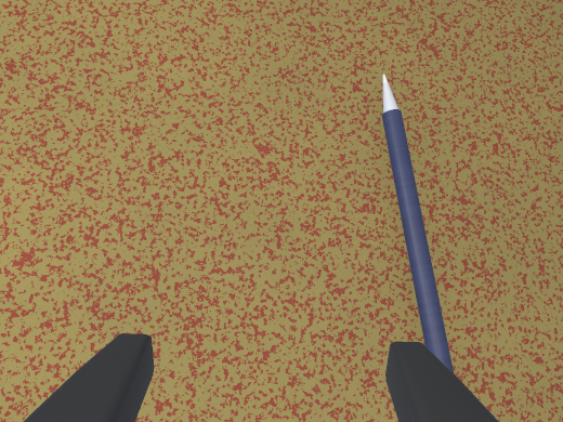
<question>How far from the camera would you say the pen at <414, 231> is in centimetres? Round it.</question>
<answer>approximately 18 centimeters</answer>
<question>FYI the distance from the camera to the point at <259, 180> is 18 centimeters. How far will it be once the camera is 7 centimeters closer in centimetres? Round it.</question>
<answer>11 centimeters</answer>
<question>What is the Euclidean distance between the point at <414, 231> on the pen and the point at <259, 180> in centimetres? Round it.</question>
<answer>approximately 6 centimeters</answer>
